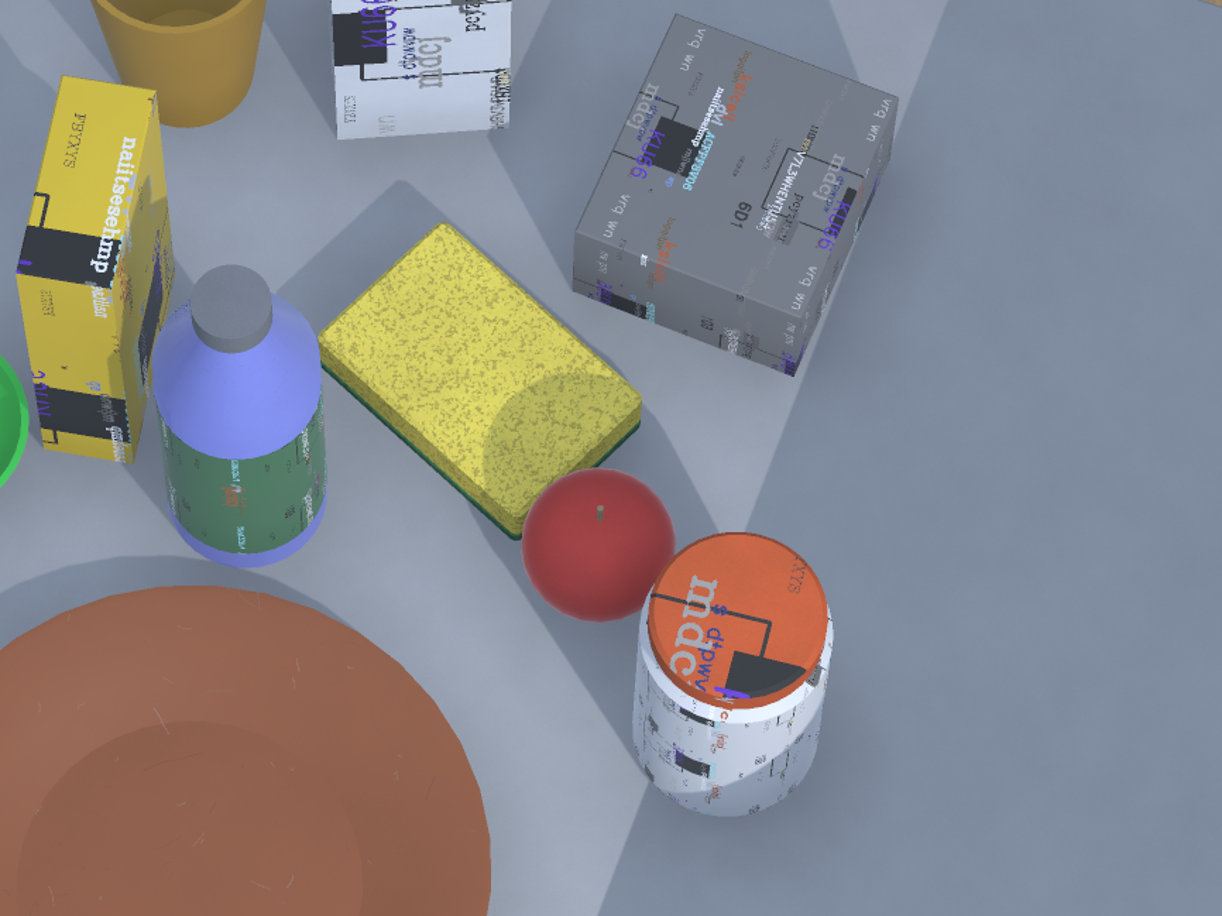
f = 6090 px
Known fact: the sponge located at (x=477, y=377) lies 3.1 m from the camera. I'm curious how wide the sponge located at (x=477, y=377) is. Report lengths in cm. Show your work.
Distance from the camera ≈ 310.0 cm (given)
Endpoints: (415, 451), (544, 308)
Apparent span = √((544 - 415)² + (451 - 308)²) = 193 px
Real span = distance from the camera · apparent span / focal length = 310.0 · 193 / 6090 = 9.8 cm
